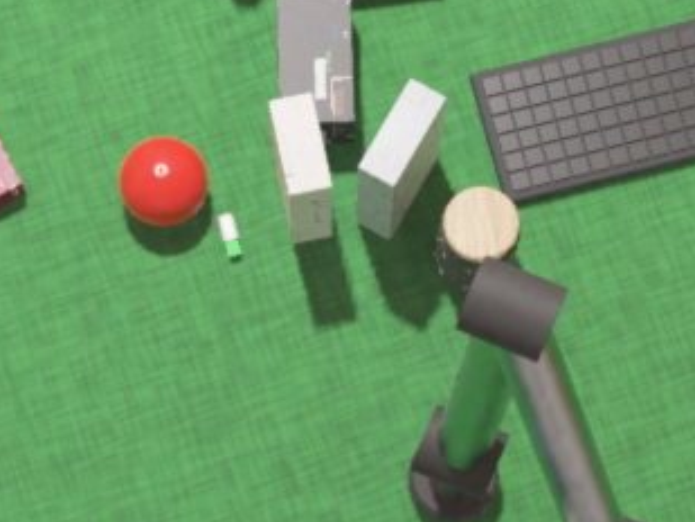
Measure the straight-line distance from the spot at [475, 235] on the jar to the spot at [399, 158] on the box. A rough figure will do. 0.1 metres
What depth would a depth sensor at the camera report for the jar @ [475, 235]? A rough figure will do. 2.3 metres
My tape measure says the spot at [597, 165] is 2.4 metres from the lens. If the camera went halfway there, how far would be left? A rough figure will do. 1.2 metres
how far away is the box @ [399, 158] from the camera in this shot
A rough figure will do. 2.2 metres
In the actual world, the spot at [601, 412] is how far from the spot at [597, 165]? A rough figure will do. 0.2 metres
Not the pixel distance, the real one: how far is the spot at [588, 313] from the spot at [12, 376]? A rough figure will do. 0.5 metres
